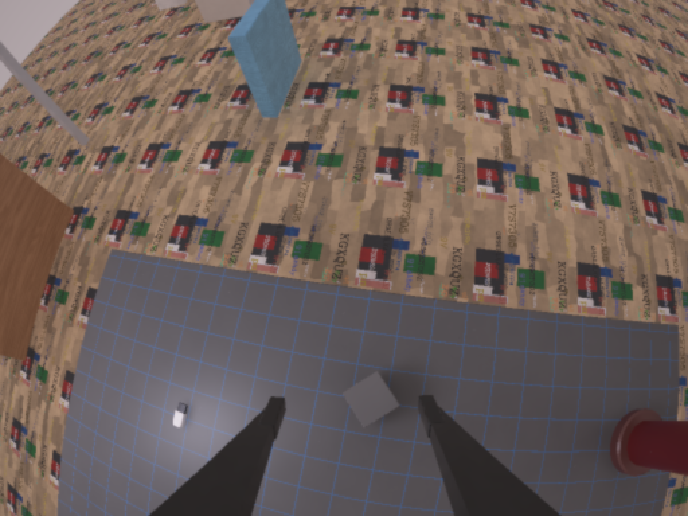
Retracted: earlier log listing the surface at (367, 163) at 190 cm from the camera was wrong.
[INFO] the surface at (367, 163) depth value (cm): 124.8
